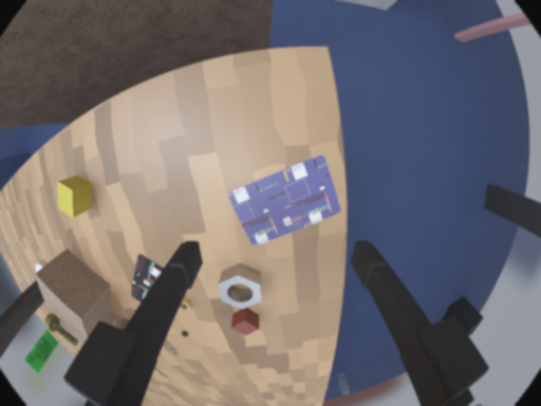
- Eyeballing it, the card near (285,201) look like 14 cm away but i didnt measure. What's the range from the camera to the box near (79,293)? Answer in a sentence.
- The box near (79,293) sits about 14.4 cm away.
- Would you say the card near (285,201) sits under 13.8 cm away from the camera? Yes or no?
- no
